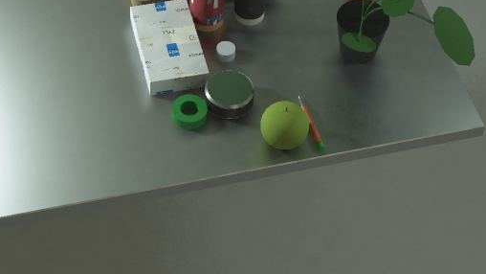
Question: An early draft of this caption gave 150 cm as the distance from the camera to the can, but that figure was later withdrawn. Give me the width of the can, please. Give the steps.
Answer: Depth ≈ 216.4 cm
Endpoints: (205, 94), (254, 94)
Span in pixels = 254 - 205 = 49 px
Focal length ≈ 1270 px
Physical span = depth * span in pixels / focal length = 216.4 * 49 / 1270 = 8.3 cm
